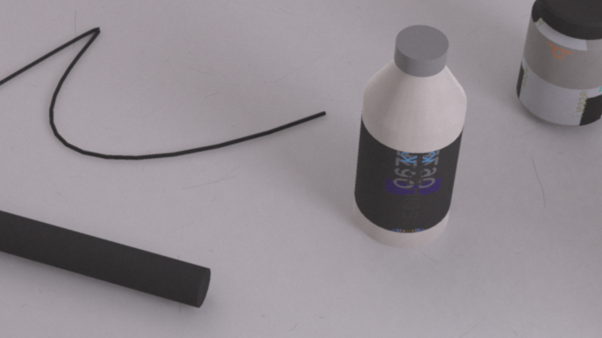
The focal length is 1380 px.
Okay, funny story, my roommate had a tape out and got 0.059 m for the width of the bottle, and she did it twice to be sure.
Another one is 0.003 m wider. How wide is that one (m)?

0.062 m

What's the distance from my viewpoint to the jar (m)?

0.886 m

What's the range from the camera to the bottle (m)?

0.8 m

